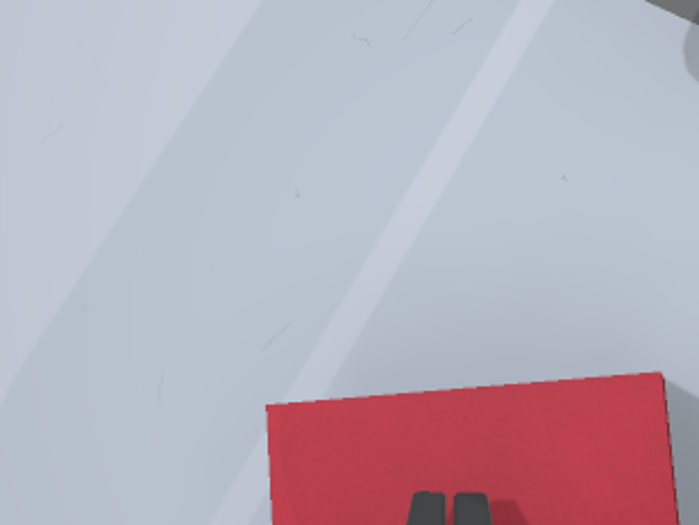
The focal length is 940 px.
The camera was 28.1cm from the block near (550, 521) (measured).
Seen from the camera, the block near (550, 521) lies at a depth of 28.1cm.
